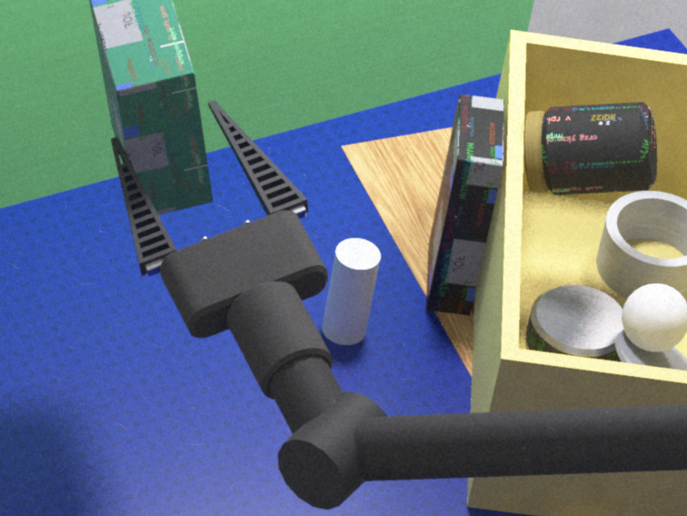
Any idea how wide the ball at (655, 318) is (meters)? ~0.06 metres
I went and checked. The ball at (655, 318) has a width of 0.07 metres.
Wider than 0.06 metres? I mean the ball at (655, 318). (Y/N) Y
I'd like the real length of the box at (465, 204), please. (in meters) ~0.24 metres
